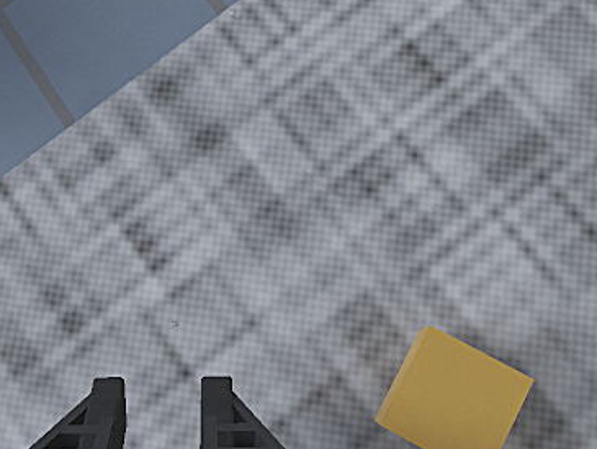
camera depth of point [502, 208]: 19.8 cm
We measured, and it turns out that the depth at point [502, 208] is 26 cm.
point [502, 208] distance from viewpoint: 26 cm
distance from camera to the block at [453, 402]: 22.2 cm
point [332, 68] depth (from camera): 27 cm
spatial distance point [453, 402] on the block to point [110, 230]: 11.5 cm
